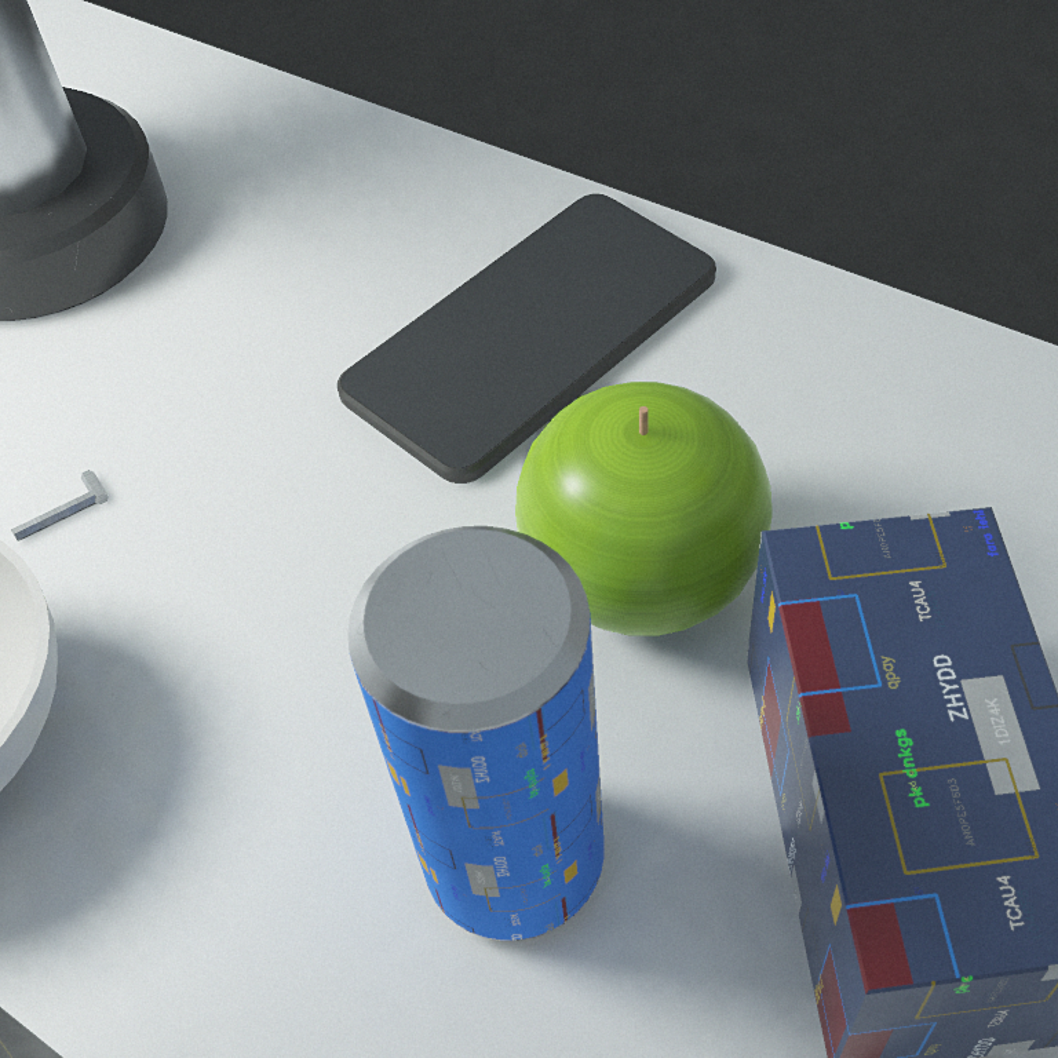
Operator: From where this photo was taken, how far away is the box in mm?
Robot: 337 millimetres
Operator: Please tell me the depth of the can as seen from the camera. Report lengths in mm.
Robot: 283 millimetres
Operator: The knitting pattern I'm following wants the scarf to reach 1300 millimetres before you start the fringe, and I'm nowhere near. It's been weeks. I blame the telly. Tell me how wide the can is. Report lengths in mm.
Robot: 51 millimetres
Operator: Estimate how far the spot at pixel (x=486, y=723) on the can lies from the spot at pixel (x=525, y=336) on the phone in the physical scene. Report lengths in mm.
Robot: 262 millimetres
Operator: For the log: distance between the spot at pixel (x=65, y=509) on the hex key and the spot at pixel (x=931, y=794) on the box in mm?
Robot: 315 millimetres
